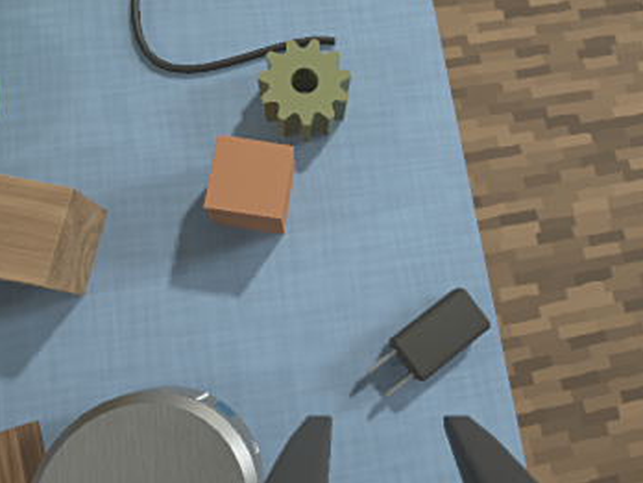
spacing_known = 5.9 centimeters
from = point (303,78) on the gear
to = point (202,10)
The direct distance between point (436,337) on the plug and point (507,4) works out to 80.3 centimeters.
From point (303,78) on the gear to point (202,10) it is 5.9 centimeters.
